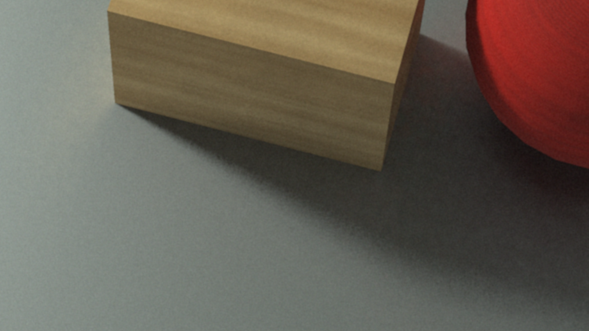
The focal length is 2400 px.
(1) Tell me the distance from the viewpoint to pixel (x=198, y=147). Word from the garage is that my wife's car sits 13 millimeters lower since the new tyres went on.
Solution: 694 millimeters
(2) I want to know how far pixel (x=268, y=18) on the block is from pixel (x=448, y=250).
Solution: 89 millimeters
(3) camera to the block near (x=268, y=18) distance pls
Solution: 647 millimeters
